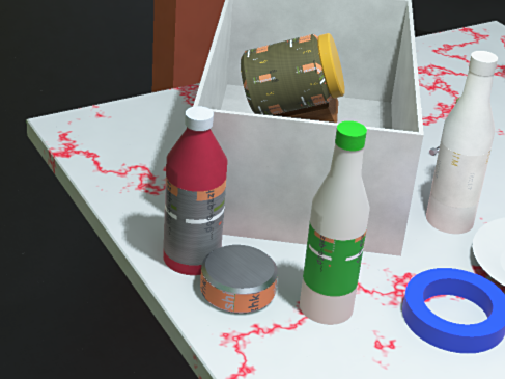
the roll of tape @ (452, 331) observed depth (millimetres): 1065
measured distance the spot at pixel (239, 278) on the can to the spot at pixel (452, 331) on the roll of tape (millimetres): 233
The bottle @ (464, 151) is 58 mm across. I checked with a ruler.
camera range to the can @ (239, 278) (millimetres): 1112
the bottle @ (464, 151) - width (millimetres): 58
